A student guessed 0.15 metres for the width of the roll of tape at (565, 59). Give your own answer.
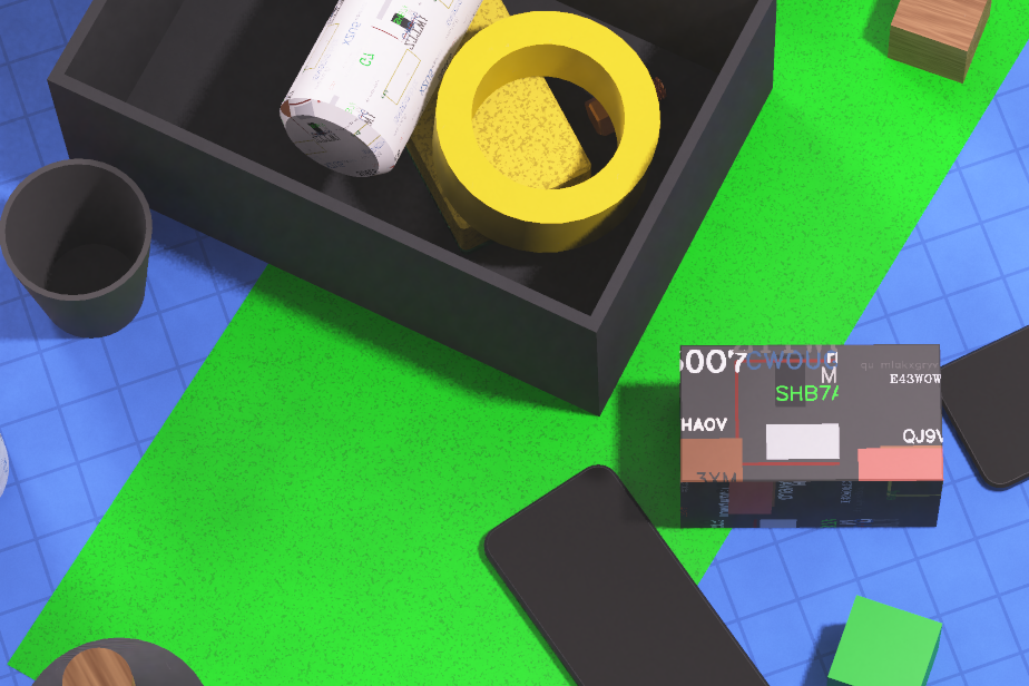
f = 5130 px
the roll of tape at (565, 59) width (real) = 0.11 metres.
